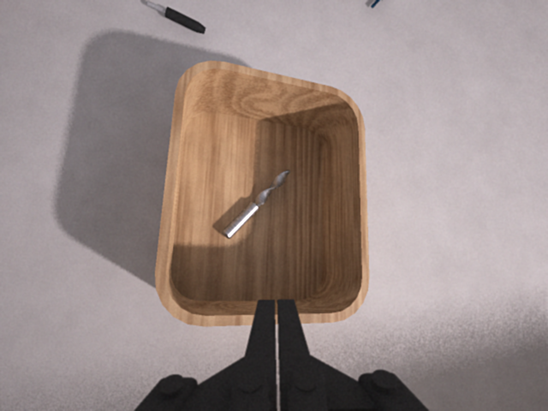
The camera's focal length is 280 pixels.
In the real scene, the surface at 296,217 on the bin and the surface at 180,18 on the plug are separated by 21.7 centimetres, point to point.
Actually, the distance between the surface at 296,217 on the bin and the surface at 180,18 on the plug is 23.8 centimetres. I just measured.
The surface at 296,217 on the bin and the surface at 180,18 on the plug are 23.8 centimetres apart.
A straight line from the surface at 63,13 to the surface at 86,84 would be 7.4 centimetres long.
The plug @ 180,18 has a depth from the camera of 29.4 centimetres.
